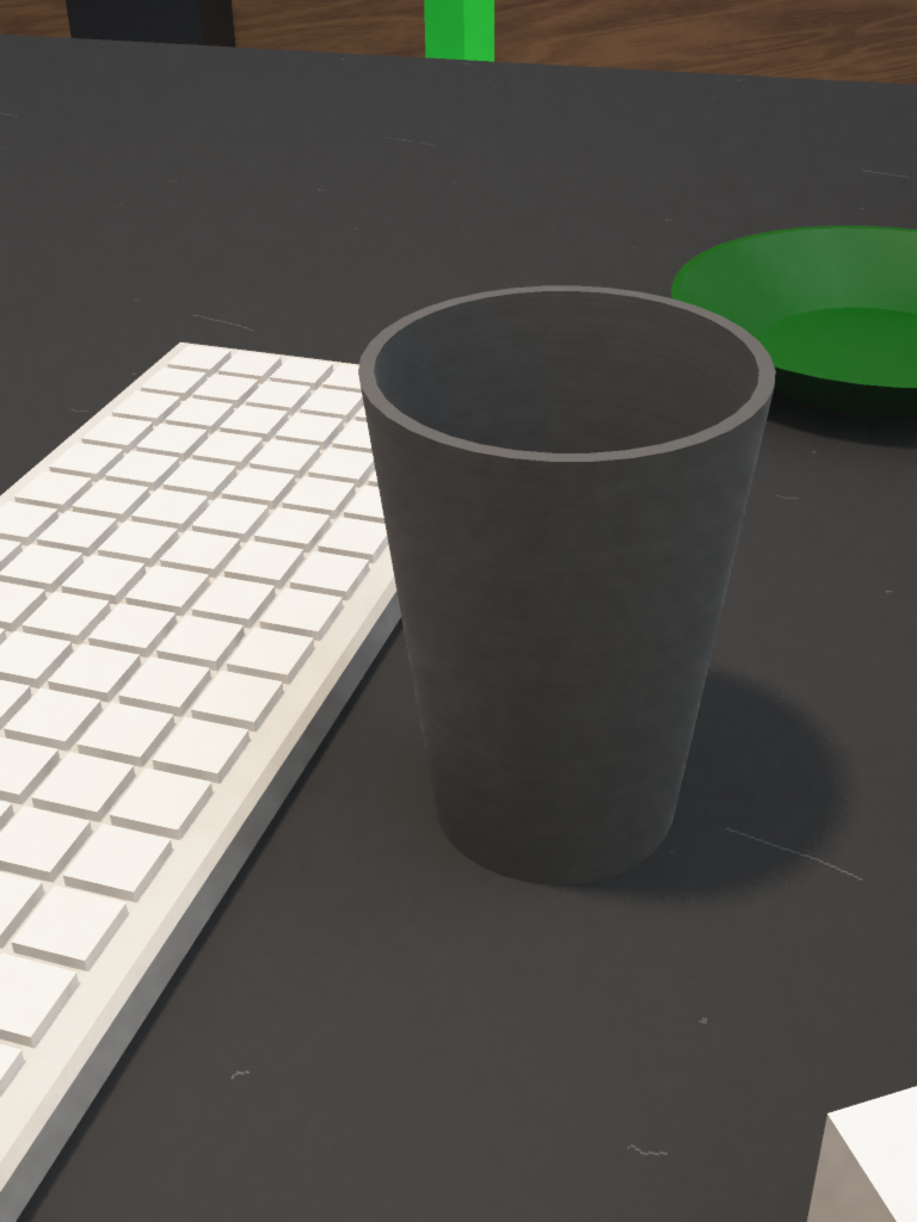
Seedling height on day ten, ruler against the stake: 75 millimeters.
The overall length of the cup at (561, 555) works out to 124 millimeters.
